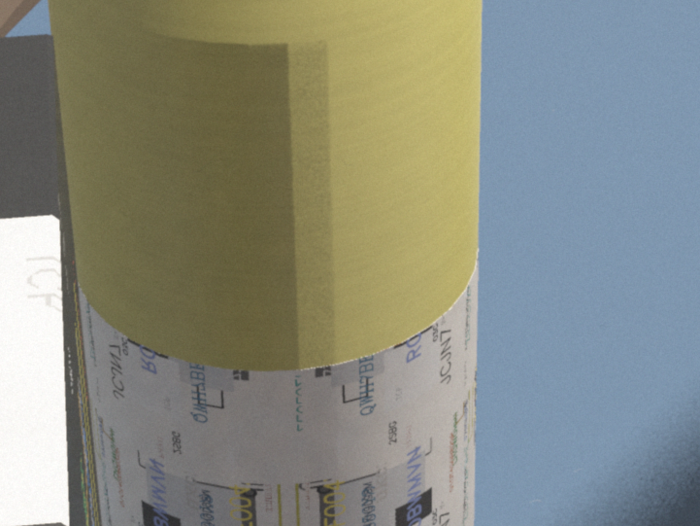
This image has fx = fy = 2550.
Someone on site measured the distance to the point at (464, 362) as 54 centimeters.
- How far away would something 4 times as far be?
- 216 centimeters.
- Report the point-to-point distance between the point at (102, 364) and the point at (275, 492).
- Roughly 4.5 centimeters.
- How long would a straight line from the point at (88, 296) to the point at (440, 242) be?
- Roughly 7.5 centimeters.
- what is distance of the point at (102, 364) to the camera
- Roughly 53.2 centimeters.
